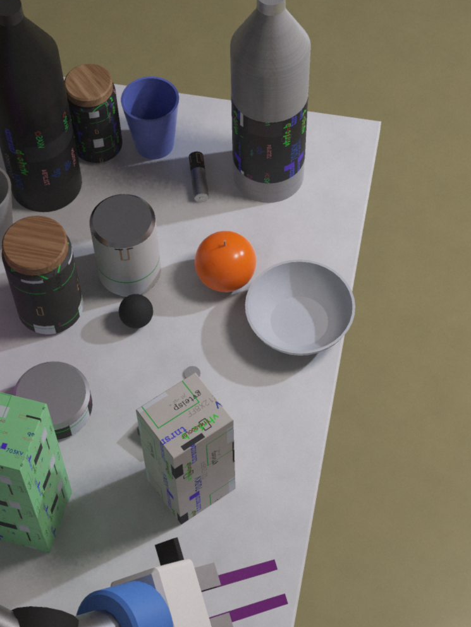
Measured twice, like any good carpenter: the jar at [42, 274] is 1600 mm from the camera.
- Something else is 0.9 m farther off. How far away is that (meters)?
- 2.5 m
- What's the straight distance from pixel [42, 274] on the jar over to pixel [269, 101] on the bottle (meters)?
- 0.34 m
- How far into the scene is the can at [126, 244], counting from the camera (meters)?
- 1.64 m
